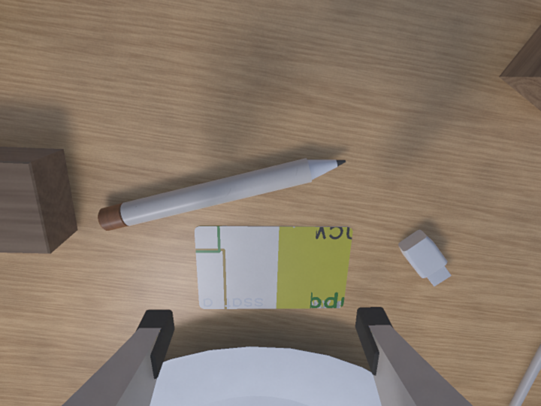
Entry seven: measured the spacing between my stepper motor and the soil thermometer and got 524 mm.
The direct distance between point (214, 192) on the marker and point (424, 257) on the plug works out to 116 mm.
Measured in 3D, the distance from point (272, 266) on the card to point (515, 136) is 142 mm.
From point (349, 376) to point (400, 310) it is 50 mm.
